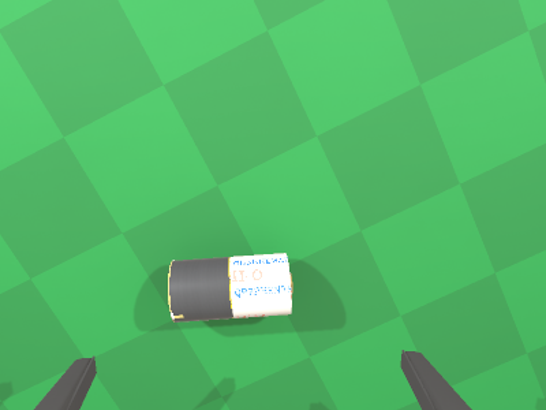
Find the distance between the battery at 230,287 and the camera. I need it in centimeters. The depth is 18.7 centimetres.
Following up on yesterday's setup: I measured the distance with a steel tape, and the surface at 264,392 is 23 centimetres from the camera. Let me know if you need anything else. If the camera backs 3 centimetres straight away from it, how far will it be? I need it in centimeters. That comes to 26 centimetres.
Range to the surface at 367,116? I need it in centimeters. 19.6 centimetres.
